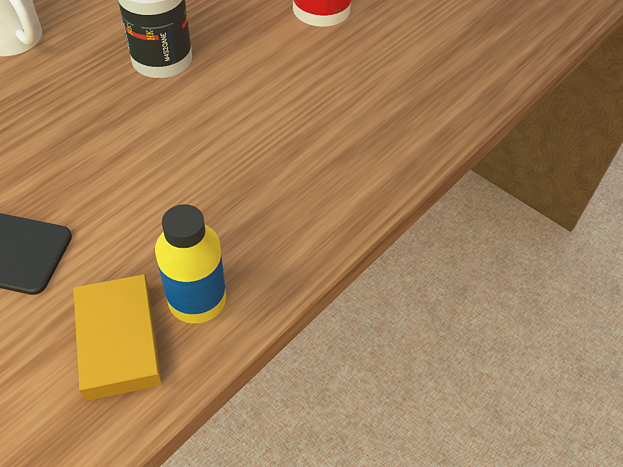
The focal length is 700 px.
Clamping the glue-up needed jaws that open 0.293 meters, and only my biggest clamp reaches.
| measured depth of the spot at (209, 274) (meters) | 0.522 |
